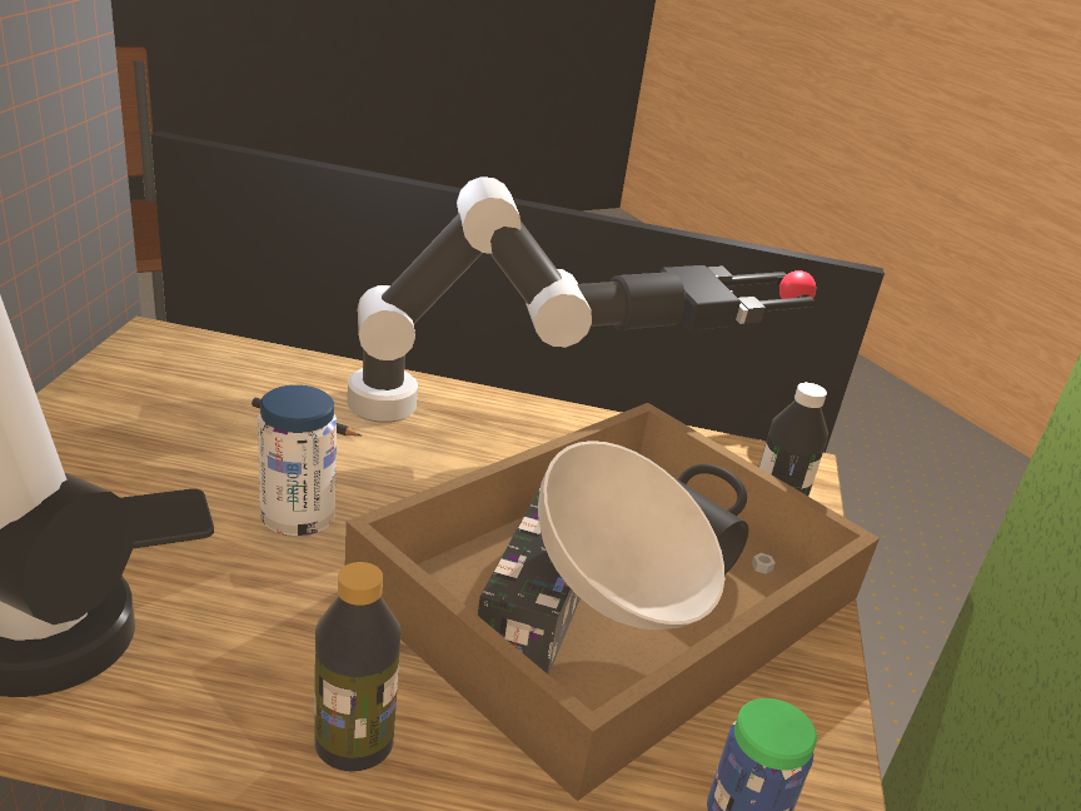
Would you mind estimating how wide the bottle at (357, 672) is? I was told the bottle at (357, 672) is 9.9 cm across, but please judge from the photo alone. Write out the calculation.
Distance from the camera ≈ 70.9 cm
Opposite edges: (315, 665), (397, 667)
Apparent size = sqrt((397 - 315)^2 + (667 - 665)^2) = 82 px
Focal length ≈ 1020 px
Actual size = distance from the camera * apparent size / focal length = 70.9 * 82 / 1020 = 5.7 cm
